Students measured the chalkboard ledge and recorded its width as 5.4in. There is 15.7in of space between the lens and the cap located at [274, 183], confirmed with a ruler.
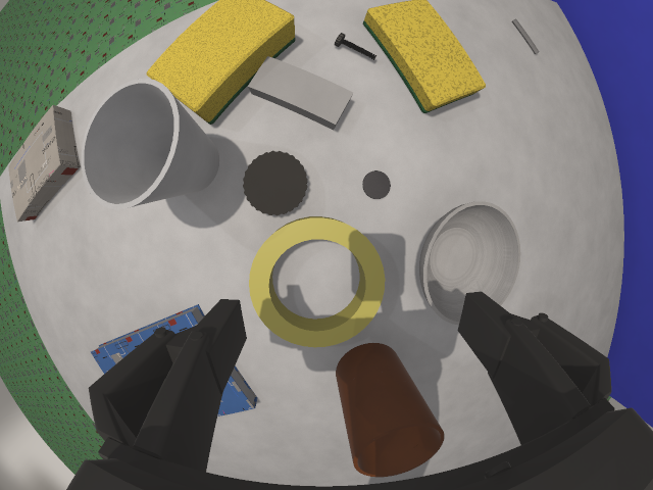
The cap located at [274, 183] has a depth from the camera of 15.7in.
